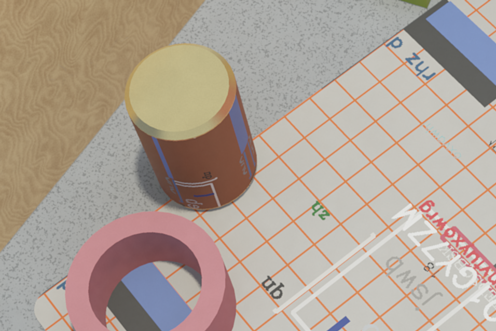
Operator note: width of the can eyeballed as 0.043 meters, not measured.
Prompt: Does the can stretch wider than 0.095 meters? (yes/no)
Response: No

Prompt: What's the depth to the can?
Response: Estimated at 0.813 meters.

